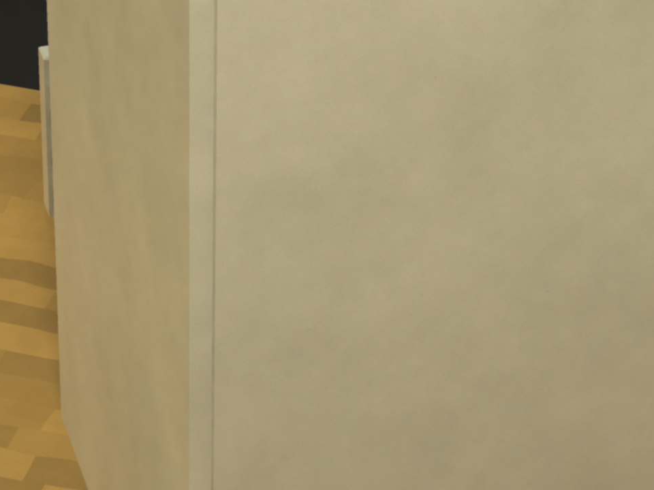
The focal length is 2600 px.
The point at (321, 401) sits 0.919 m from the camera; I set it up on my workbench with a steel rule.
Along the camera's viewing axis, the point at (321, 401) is 0.919 m out.
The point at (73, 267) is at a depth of 1.095 m.
